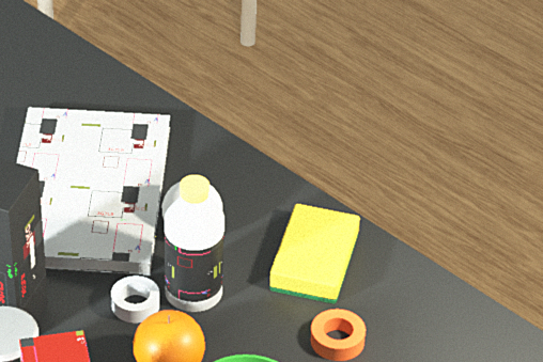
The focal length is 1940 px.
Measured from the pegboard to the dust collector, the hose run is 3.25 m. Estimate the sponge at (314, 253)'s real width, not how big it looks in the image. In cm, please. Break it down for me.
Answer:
Depth ≈ 210.6 cm
Endpoints: (281, 242), (347, 264)
Apparent size = √((347 − 281)² + (264 − 242)²) = 70 px
True size = depth × apparent size ÷ focal length = 210.6 × 70 ÷ 1940 = 7.6 cm
